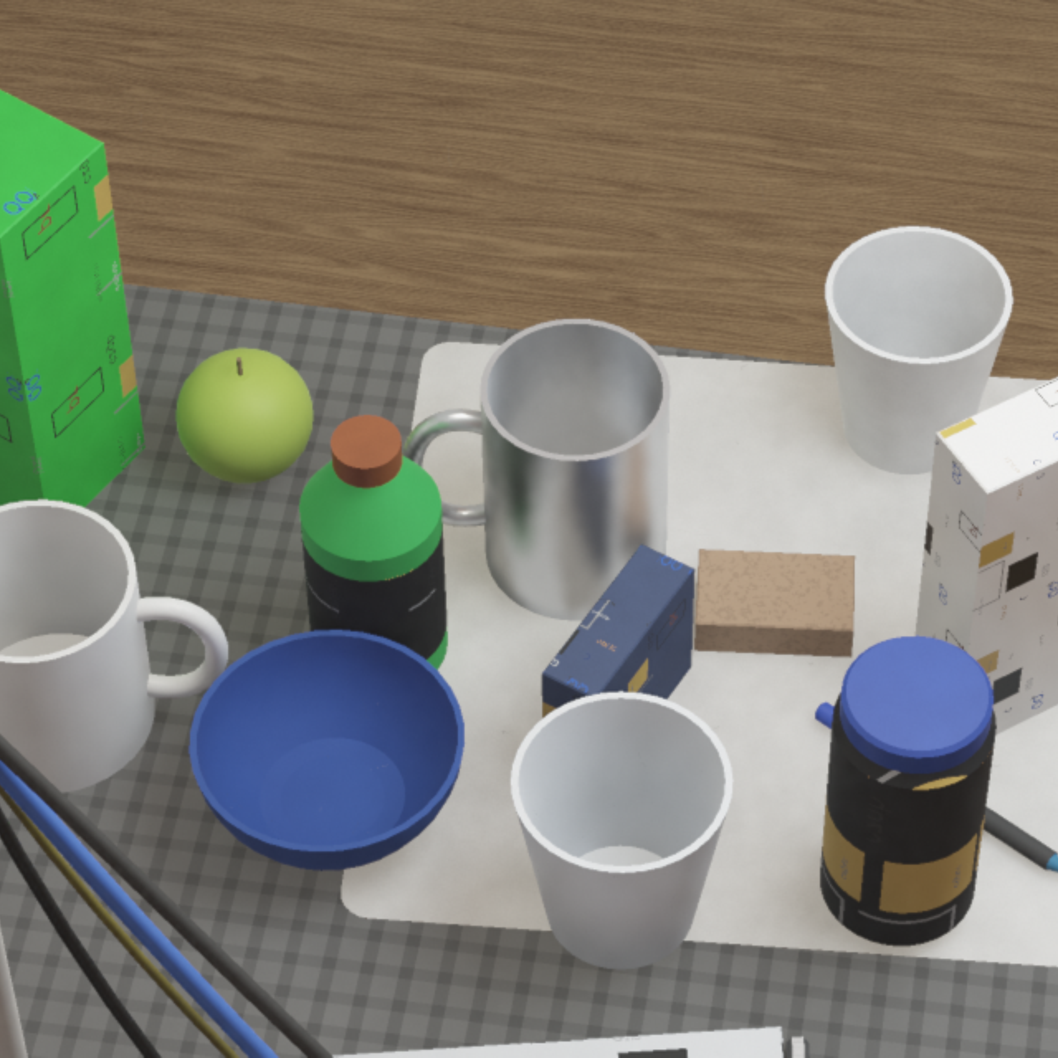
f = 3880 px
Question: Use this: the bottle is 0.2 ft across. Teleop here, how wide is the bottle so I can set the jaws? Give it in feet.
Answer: 0.2 ft

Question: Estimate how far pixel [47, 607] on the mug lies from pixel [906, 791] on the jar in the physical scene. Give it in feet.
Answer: 1.4 ft

